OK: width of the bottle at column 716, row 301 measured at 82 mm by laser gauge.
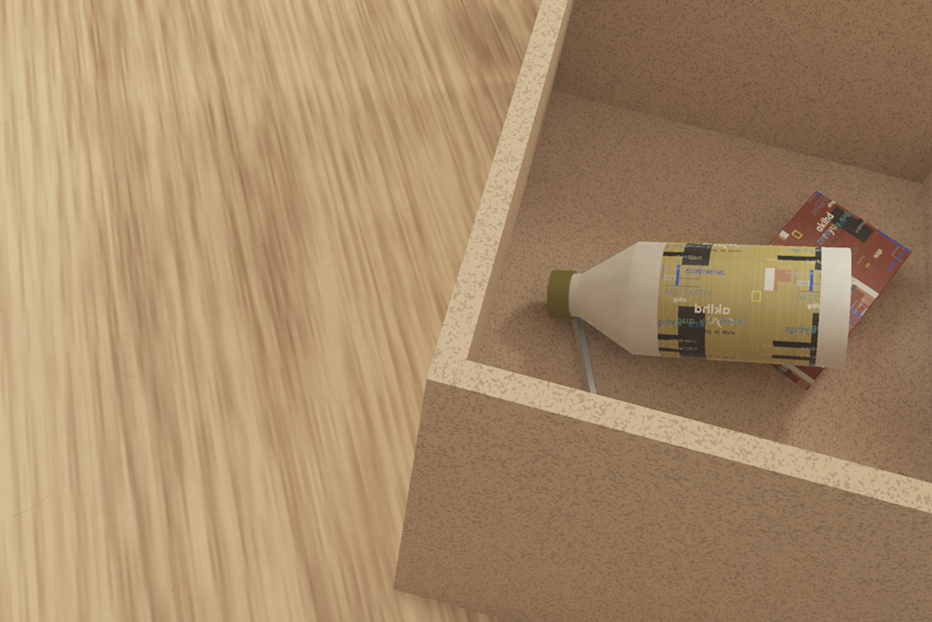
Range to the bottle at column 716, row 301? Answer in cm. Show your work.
Physical span = 8.2 cm, as given
Edge pixels: (695, 358), (701, 243)
Span in pixels = sqrt((701 - 695)**2 + (358 - 243)**2) = 115 px
Focal length ~ 990 px
Distance = focal length * physical span / span in pixels = 990 * 8.2 / 115 = 70.6 cm
